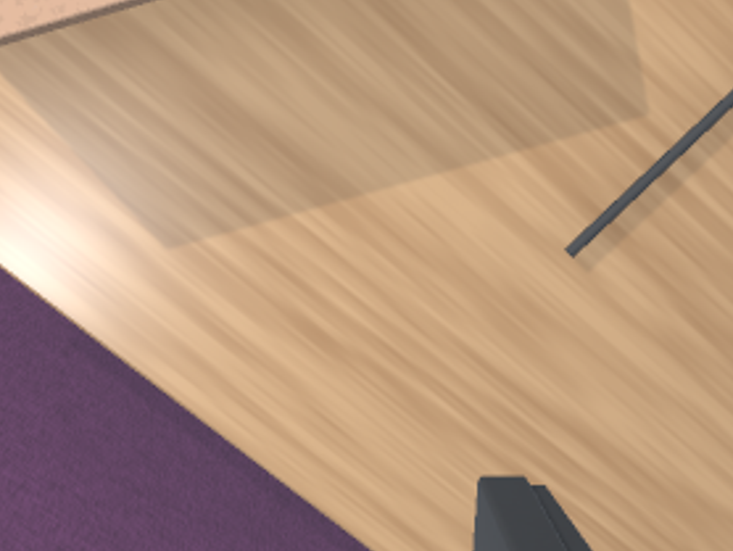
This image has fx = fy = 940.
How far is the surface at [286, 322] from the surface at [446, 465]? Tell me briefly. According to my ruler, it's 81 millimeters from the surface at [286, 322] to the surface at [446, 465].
Based on your figure, 81 millimeters.
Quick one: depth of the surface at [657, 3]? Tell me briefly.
The depth is 314 millimeters.
